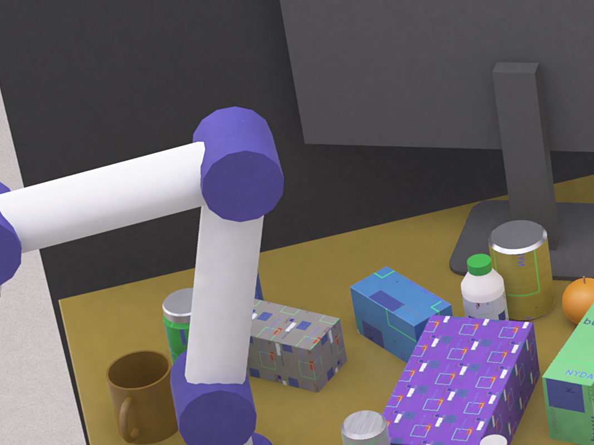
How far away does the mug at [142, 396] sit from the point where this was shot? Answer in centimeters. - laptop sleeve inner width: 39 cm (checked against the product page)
339
